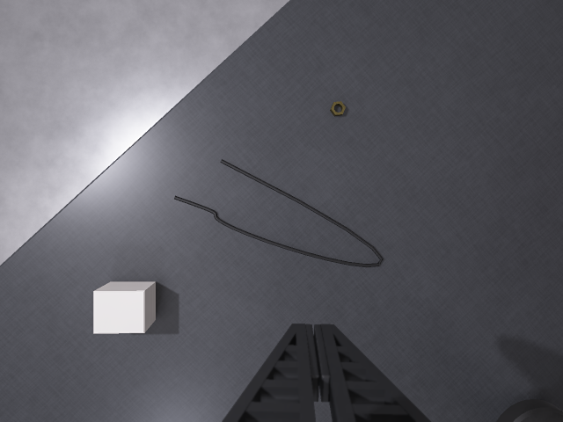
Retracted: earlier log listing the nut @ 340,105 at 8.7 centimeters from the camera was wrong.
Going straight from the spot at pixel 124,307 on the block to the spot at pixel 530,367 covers 41.5 centimeters.
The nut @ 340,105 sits 40 centimeters from the camera.
